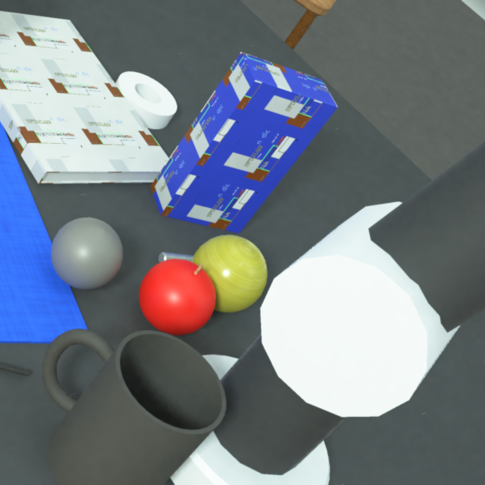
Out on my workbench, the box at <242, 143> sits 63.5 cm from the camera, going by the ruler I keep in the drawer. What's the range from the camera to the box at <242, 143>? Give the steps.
Distance from the camera ~ 63.5 cm, as given
No estimate is needed, so the answer is 63.5 cm.
